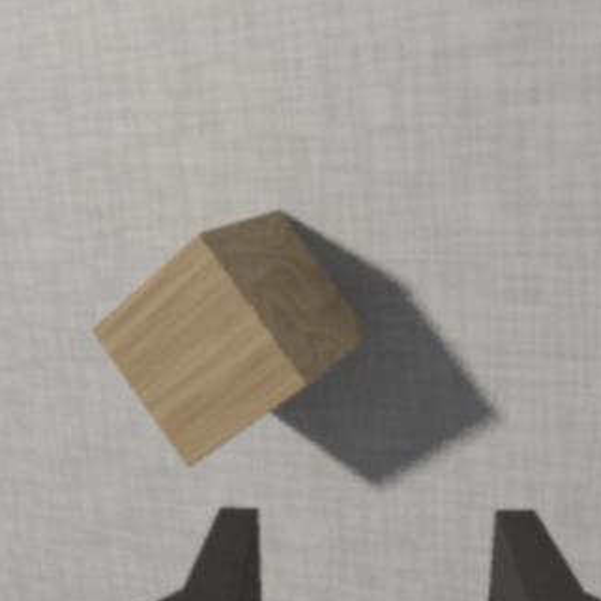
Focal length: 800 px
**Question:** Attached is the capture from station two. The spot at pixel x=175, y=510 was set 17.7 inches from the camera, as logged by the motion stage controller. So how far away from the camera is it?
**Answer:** 17.7 inches

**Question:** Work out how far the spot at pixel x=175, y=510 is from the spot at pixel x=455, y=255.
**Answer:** 8.6 inches

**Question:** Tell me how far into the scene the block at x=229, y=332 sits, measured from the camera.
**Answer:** 12.6 inches

